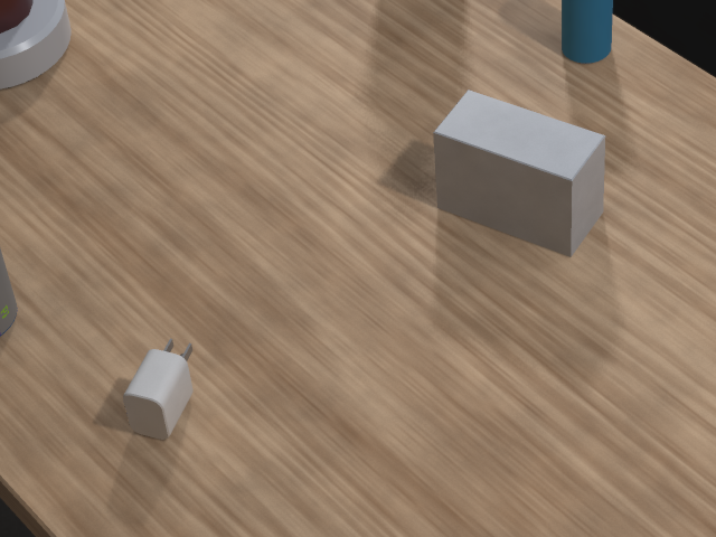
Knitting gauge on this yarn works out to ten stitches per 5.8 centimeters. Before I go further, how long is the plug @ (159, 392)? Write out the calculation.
Distance from the camera ≈ 116.1 cm
Endpoints: (137, 432), (178, 355)
Size in pixels = sqrt((178 - 137)^2 + (432 - 355)^2) = 87 px
Focal length ≈ 1950 px
Actual size = distance from the camera * size in pixels / focal length = 116.1 * 87 / 1950 = 5.2 cm
